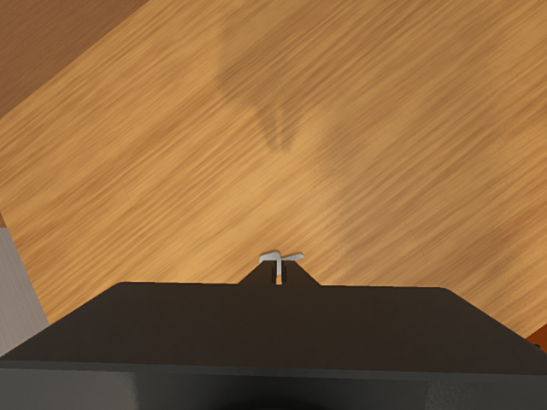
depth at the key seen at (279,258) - 24 centimeters
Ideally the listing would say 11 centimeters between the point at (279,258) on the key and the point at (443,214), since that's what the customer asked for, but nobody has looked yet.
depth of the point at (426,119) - 25 centimeters
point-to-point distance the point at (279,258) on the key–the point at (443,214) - 18 centimeters
